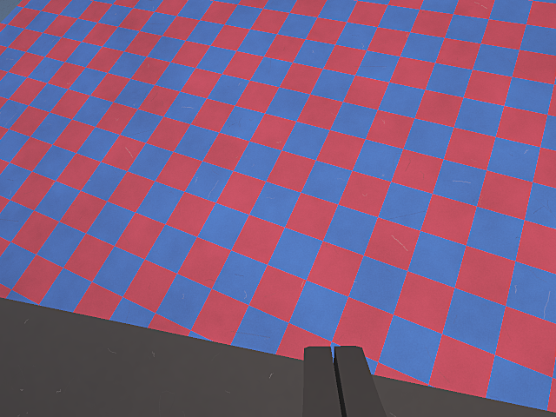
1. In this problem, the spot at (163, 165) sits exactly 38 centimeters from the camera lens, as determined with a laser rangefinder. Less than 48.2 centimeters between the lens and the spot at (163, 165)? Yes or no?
yes
